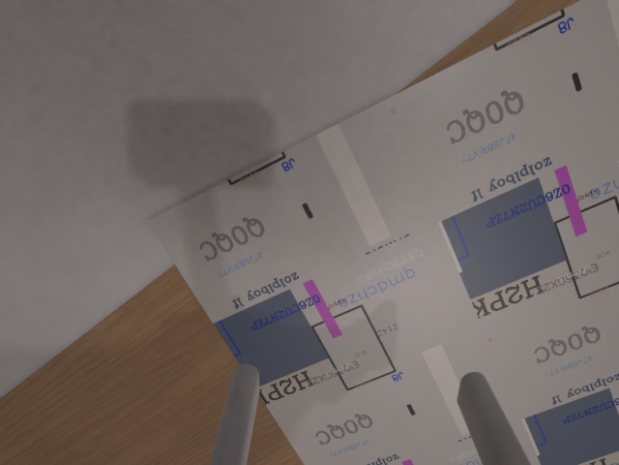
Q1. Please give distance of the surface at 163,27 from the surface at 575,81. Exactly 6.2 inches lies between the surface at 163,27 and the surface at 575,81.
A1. The Euclidean distance from the surface at 163,27 to the surface at 575,81 measures 6.2 inches.

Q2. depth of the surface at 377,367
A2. The depth of the surface at 377,367 is 8.1 inches.

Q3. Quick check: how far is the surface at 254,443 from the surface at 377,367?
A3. In the real scene, the surface at 254,443 and the surface at 377,367 are separated by 3.1 inches, point to point.

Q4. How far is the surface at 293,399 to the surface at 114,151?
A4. The surface at 293,399 and the surface at 114,151 are 5.6 inches apart.

